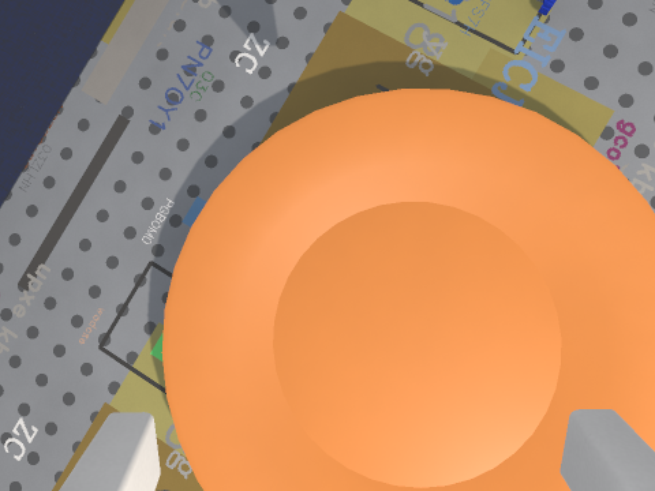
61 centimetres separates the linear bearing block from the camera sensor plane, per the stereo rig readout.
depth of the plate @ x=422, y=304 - 27.1 centimetres
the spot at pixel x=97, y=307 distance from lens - 28.7 centimetres
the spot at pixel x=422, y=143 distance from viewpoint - 26.8 centimetres
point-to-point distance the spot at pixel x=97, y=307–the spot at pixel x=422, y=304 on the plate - 16.8 centimetres
